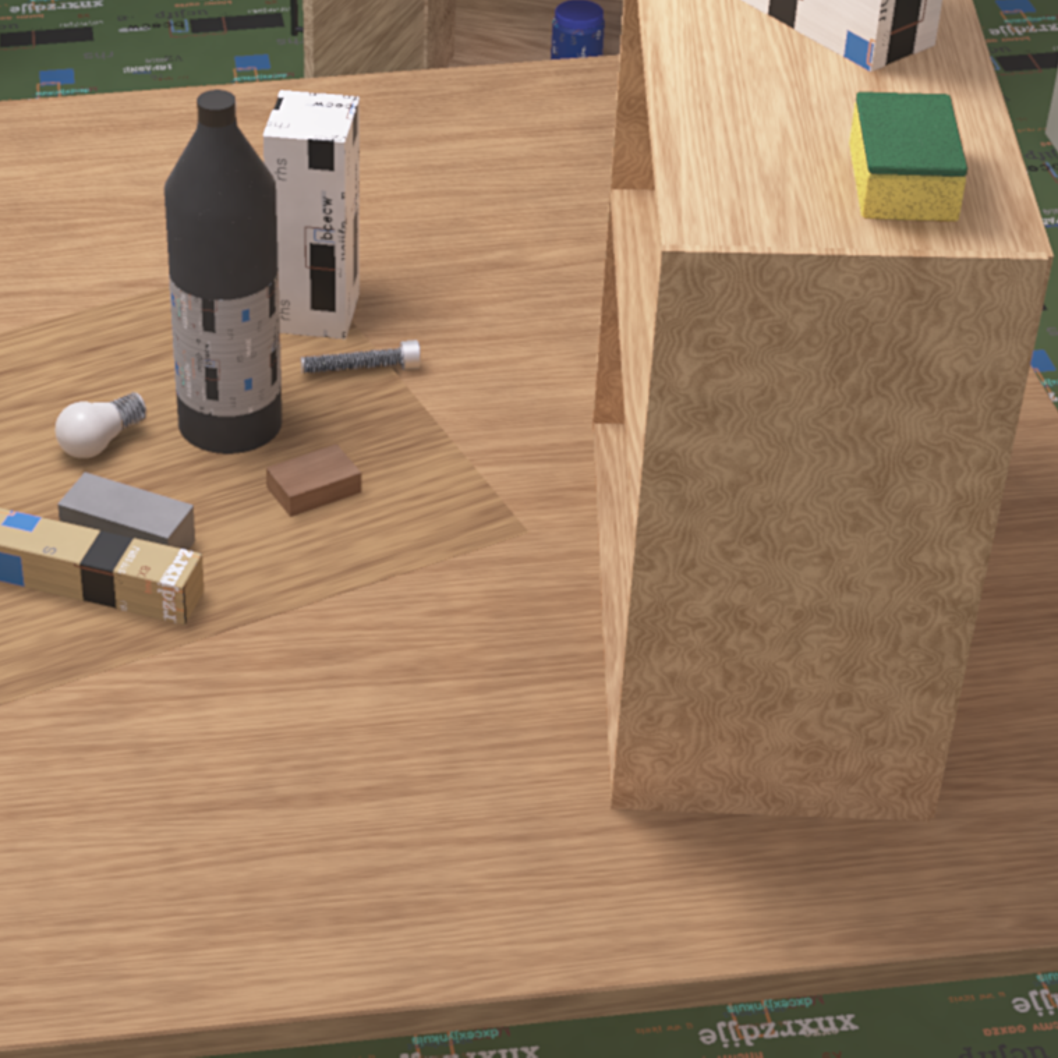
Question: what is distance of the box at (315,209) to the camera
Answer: 2.04 meters

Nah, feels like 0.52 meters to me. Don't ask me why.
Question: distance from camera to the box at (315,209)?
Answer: 2.04 meters

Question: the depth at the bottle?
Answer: 1.89 meters

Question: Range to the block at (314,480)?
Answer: 1.93 meters

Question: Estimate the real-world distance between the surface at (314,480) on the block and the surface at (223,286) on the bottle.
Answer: 0.17 meters

